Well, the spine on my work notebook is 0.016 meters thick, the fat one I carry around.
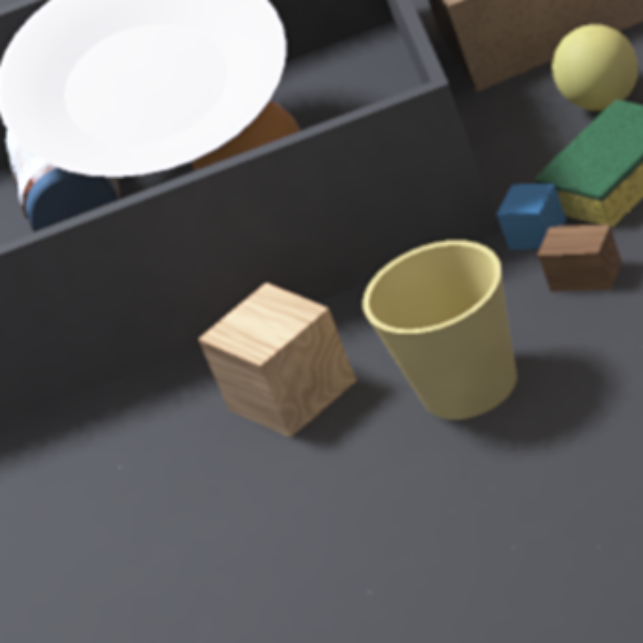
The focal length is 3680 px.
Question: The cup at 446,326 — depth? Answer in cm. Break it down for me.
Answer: Physical span ≈ 10.6 cm
Edges: (425, 247), (454, 417)
Span in pixels = √((454 − 425)² + (417 − 247)²) = 172 px
Depth = focal length × physical span ÷ span in pixels = 3680 × 10.6 ÷ 172 = 226.8 cm
